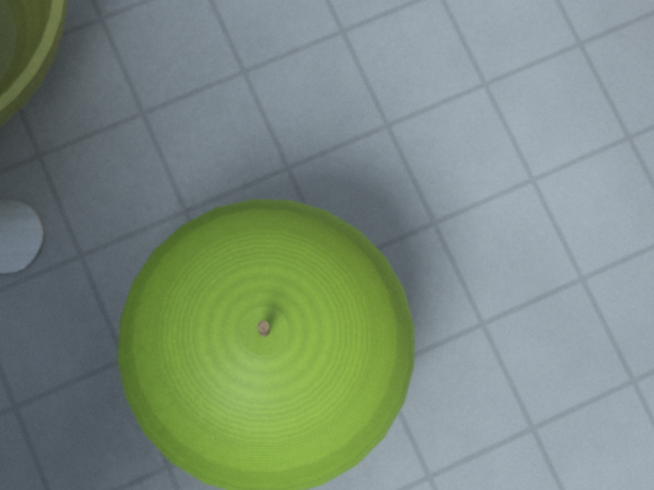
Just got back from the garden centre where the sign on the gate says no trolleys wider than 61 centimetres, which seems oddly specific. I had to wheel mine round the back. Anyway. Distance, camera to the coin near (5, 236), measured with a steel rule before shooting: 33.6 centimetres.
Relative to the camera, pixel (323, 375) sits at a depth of 25.4 centimetres.
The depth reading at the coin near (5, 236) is 33.6 centimetres.
